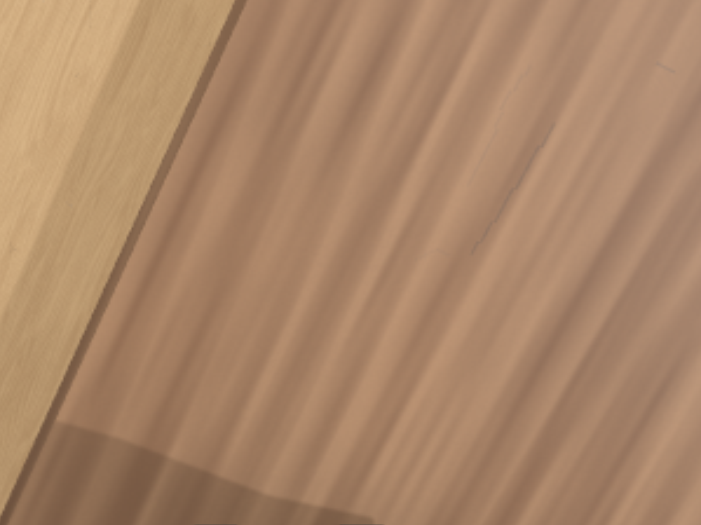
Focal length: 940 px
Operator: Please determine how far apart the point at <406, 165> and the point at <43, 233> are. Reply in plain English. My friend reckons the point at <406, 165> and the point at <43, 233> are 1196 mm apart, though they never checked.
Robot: Measured point to point, the point at <406, 165> and the point at <43, 233> are 976 mm apart.
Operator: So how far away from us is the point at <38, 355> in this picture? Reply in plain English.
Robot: The range from the camera to the point at <38, 355> is 1105 mm.
